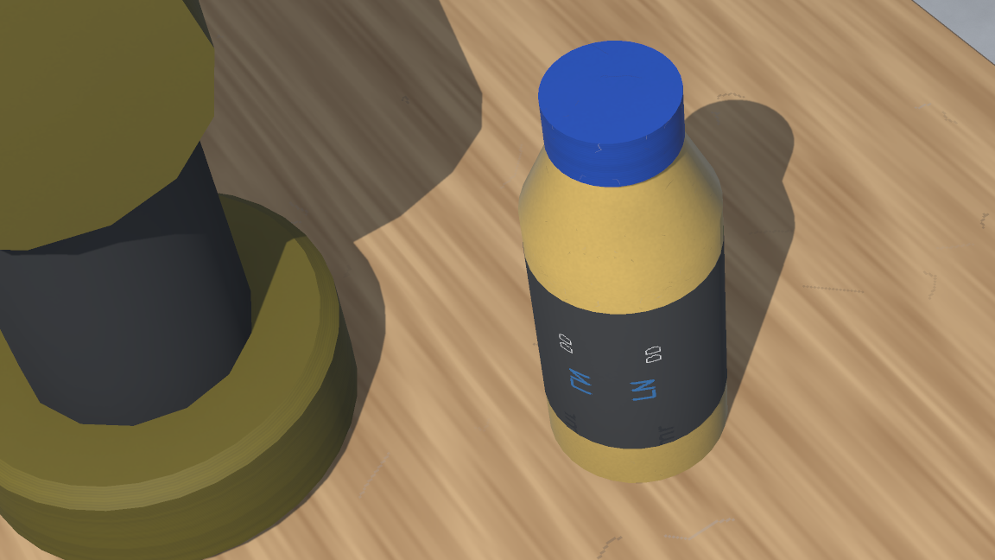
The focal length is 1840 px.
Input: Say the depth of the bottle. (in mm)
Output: 389
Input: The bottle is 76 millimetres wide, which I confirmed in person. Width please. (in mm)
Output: 76
